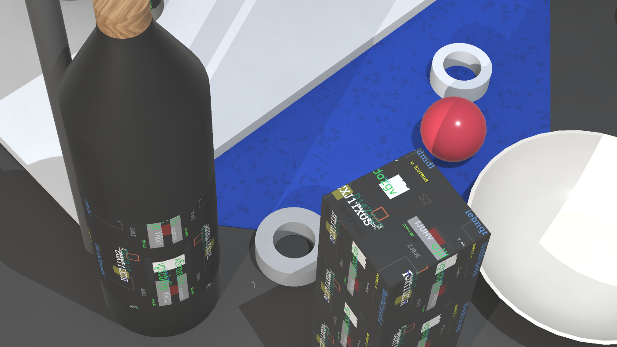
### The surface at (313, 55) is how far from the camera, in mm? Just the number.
984

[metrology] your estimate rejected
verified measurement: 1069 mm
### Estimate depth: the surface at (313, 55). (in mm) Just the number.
1069

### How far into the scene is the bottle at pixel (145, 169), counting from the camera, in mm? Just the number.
727

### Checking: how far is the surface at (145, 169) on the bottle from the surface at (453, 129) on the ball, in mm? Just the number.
339

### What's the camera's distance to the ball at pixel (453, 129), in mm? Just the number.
979

